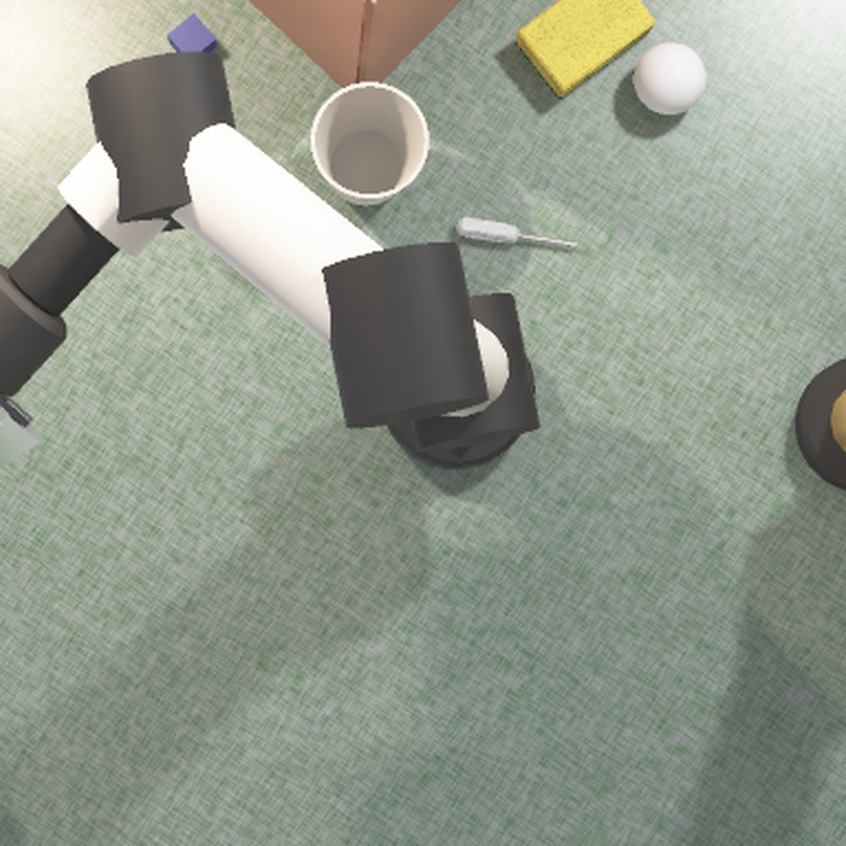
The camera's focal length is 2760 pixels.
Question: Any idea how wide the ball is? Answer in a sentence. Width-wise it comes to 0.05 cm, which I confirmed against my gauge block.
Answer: It looks closer to 0.05 m, so I'd double-check that 0.05 cm.

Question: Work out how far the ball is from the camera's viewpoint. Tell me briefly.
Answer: Maybe 2.15 m.

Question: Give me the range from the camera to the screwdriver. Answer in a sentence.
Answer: The depth is 2.18 m.

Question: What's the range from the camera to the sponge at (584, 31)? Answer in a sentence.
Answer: The camera is 2.18 m from the sponge at (584, 31).

